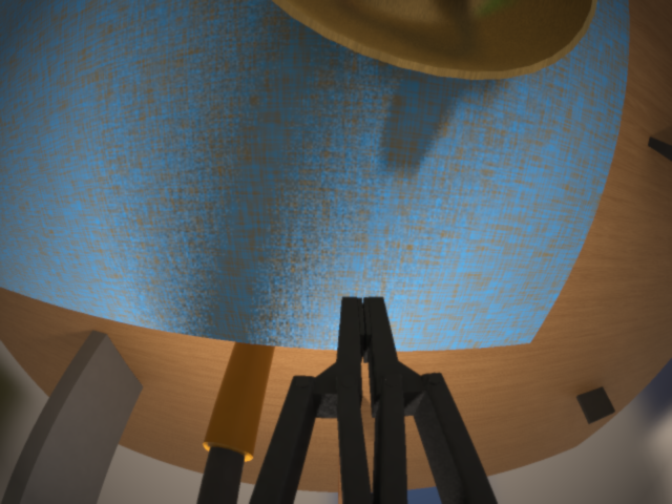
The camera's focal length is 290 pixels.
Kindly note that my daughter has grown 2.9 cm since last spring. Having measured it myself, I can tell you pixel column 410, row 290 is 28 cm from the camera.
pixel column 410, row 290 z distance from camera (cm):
28
